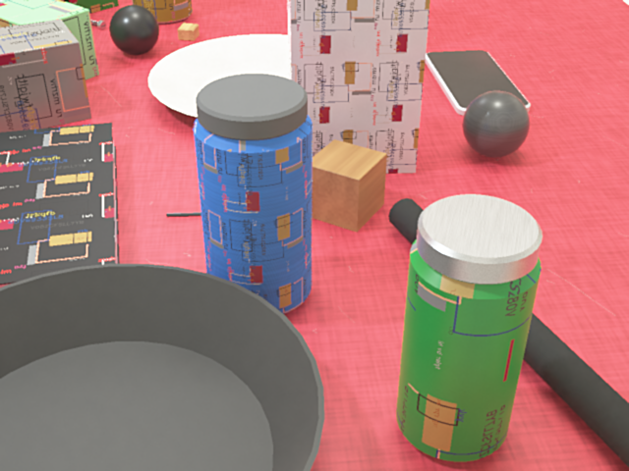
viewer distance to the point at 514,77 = 85cm
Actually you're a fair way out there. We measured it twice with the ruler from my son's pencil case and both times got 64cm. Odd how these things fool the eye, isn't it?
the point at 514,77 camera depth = 64cm
